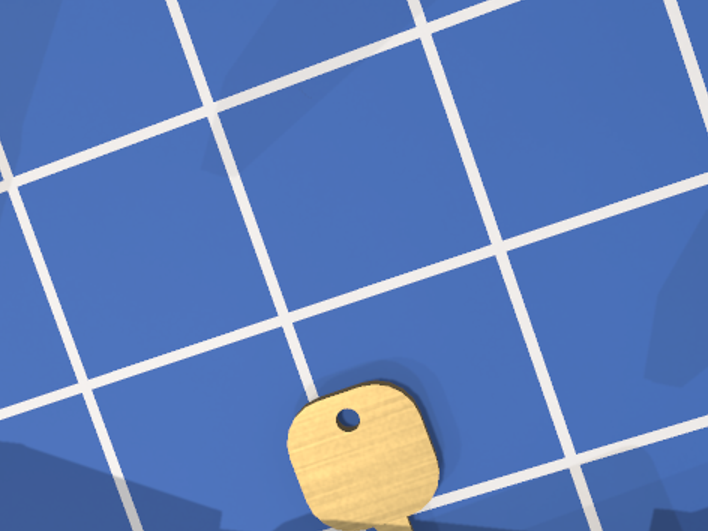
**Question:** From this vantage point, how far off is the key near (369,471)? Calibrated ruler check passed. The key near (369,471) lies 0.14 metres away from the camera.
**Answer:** 0.14 metres

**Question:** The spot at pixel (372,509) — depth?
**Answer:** Roughly 0.14 metres

